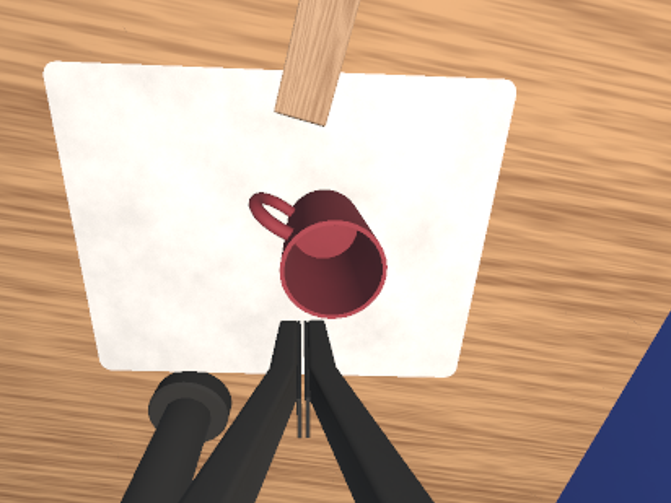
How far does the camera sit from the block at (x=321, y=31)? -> 21.9 centimetres
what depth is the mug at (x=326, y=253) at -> 32 centimetres
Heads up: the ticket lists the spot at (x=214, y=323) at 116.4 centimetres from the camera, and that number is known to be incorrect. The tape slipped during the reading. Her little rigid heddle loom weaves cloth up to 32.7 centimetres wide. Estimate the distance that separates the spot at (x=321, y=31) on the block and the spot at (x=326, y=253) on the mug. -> 18.6 centimetres
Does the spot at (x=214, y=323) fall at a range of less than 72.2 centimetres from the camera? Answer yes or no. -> Yes
